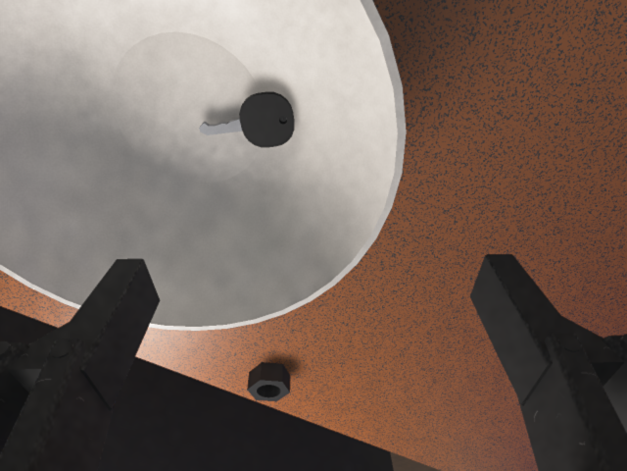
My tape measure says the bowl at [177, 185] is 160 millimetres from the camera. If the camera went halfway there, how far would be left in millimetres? 80 millimetres
